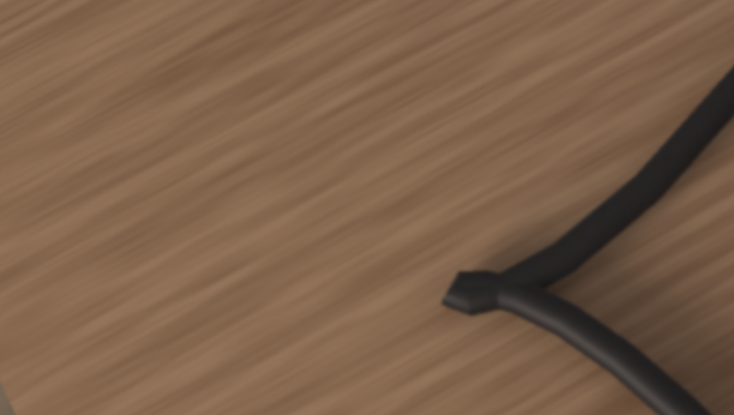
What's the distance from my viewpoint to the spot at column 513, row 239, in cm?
25
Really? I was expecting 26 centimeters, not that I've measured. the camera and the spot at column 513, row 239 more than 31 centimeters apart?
no
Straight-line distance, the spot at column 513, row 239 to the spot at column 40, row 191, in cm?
8
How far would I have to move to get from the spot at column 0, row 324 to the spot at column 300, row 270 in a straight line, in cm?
5
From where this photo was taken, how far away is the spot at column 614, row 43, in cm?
27
